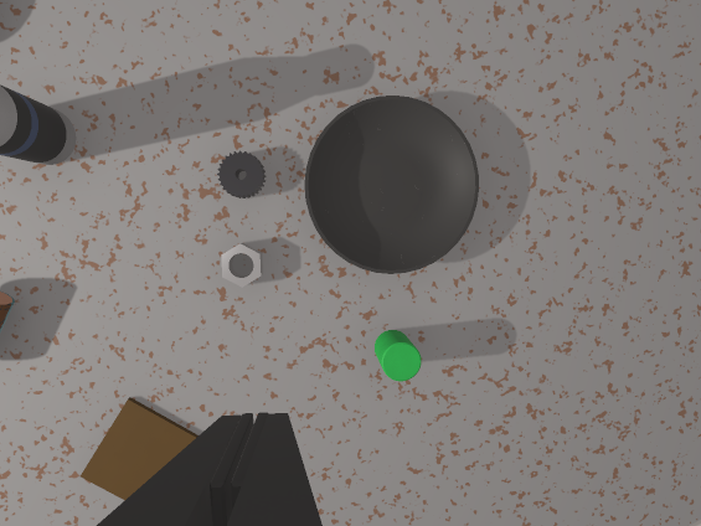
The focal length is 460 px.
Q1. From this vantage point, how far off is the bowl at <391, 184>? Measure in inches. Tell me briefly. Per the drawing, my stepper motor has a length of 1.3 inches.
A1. 15.6 inches or so.

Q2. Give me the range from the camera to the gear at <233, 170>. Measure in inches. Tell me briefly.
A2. The camera is 14.6 inches from the gear at <233, 170>.

